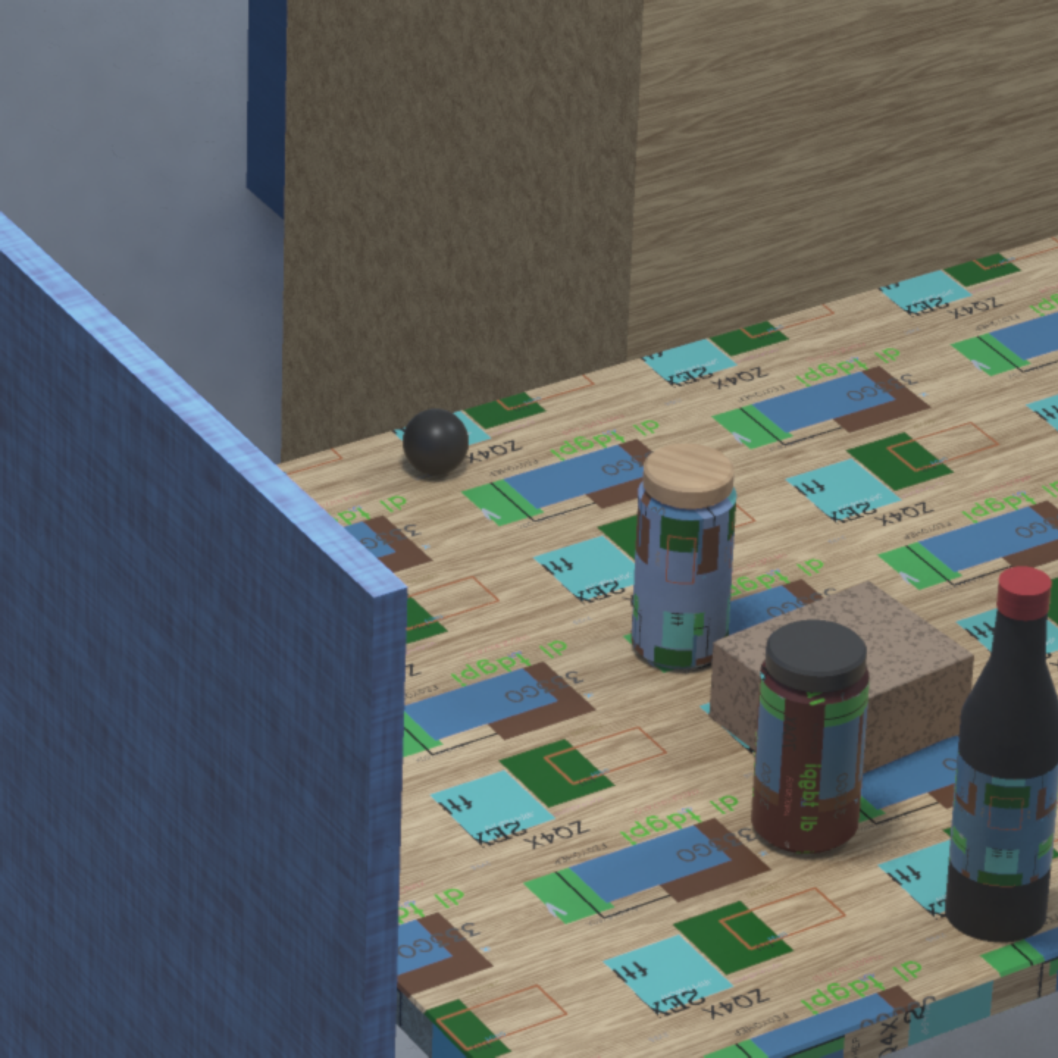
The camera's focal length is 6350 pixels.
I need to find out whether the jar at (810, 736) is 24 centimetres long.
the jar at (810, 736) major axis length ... 14 centimetres
